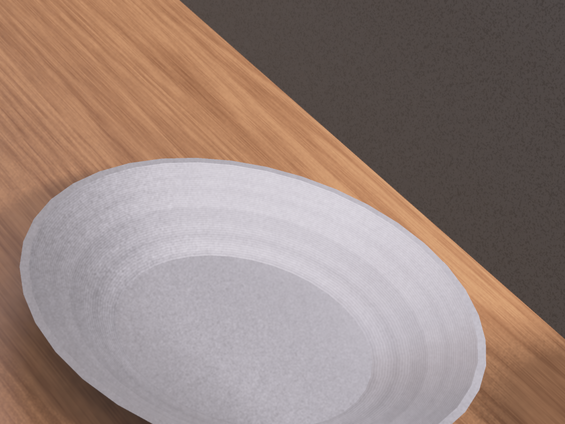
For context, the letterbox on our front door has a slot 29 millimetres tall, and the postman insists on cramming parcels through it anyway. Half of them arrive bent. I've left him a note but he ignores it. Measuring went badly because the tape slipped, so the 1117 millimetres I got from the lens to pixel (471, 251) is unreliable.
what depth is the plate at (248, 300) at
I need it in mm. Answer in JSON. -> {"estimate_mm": 526}
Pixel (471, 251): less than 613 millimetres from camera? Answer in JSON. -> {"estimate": false}
